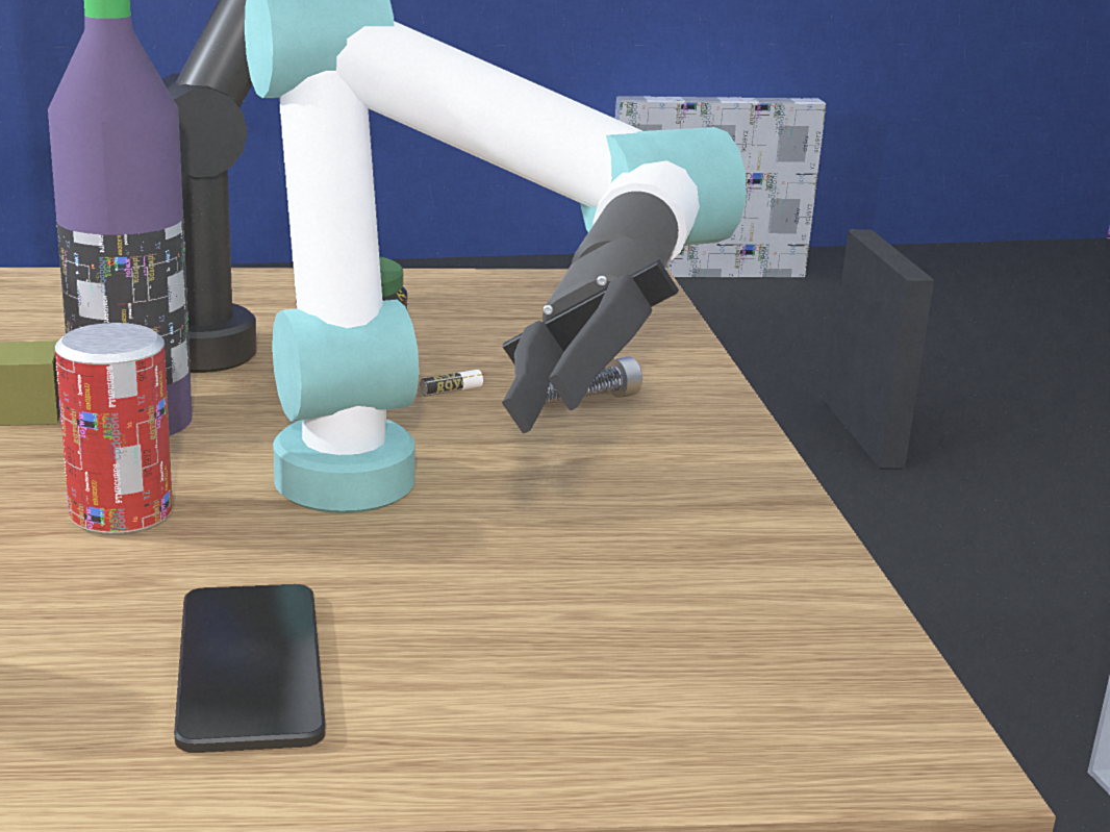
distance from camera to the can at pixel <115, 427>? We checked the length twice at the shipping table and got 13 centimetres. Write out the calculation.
True size ≈ 13.0 cm (as stated)
Opposite edges: (107, 323), (124, 535)
Size in pixels = √((124 - 107)² + (535 - 323)²) = 213 px
Focal length ≈ 1480 px
Depth = focal length × true size / size in pixels = 1480 × 13.0 / 213 = 90.3 cm
